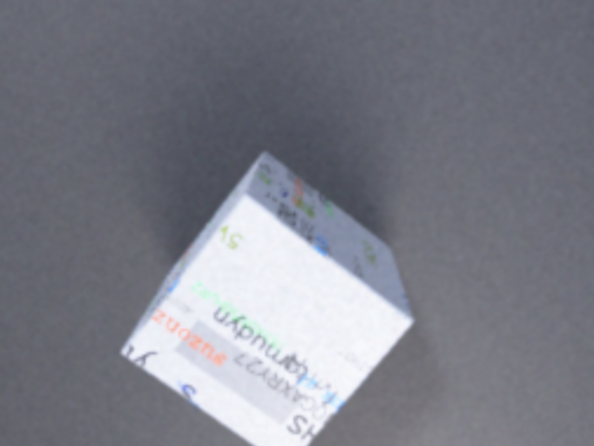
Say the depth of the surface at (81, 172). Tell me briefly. About 0.31 m from the camera.
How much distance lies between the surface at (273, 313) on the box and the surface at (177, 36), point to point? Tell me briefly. 0.12 m
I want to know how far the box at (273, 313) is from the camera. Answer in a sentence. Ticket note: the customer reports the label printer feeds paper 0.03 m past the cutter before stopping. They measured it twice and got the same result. I'd say 0.23 m.
